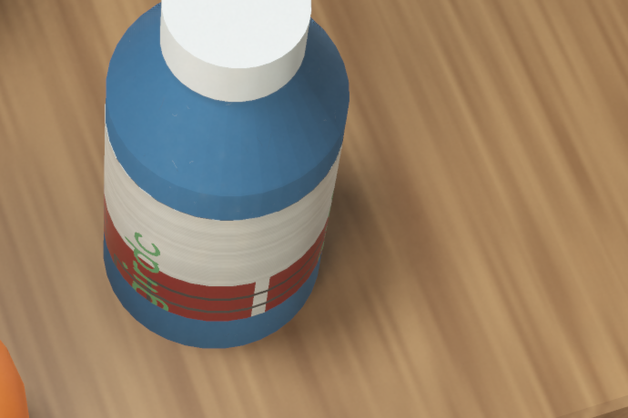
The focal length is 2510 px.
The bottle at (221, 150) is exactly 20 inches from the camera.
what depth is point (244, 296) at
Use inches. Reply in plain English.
That's 21.9 inches.
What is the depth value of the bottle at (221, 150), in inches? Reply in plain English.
The camera is 20 inches from the bottle at (221, 150).
